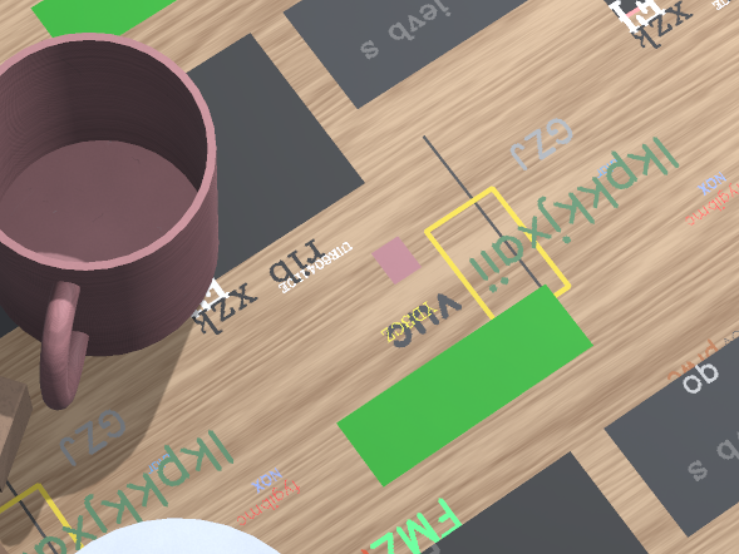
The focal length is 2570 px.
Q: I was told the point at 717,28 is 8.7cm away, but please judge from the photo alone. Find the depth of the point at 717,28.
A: About 104.1cm.
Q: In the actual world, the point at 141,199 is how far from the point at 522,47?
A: About 16.6cm.
